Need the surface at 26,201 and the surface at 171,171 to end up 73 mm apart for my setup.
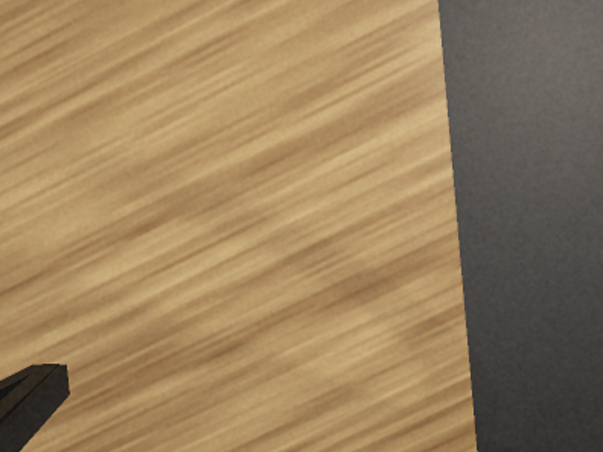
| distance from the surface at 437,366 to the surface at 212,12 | 116 mm |
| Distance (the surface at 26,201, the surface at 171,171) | 41 mm |
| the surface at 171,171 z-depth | 253 mm |
